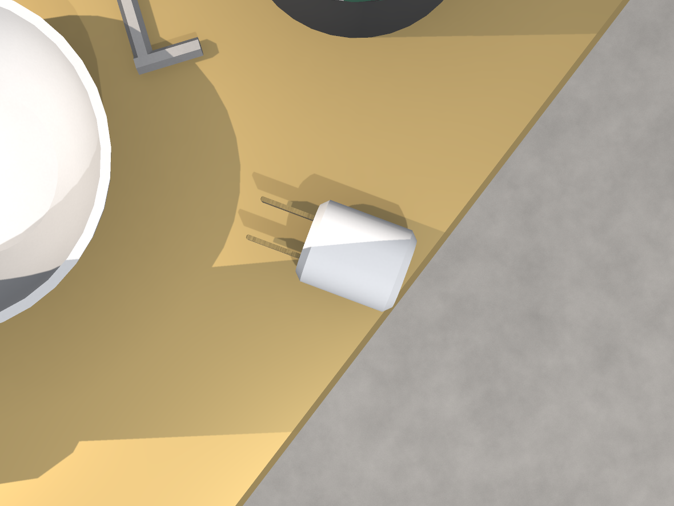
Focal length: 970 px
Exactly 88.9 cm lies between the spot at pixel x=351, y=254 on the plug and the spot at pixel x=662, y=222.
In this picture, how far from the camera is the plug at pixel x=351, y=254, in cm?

29.5 centimeters

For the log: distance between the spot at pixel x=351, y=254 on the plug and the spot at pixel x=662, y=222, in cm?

88.9 centimeters

